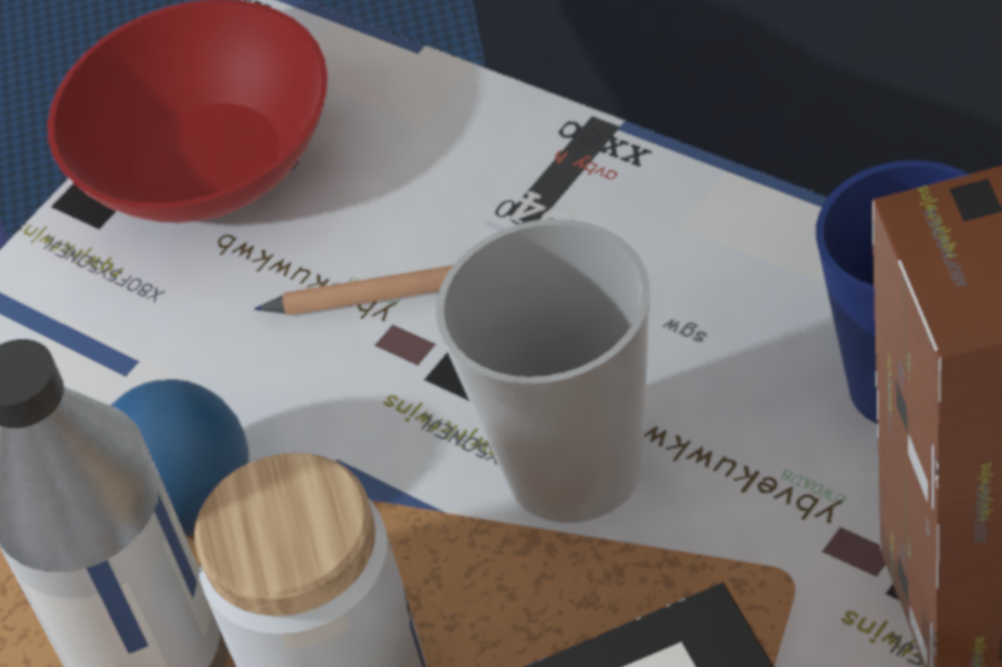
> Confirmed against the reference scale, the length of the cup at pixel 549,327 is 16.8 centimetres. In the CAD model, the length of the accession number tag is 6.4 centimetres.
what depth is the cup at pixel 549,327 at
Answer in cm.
~134.1 centimeters
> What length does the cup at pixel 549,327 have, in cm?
16.8 centimeters
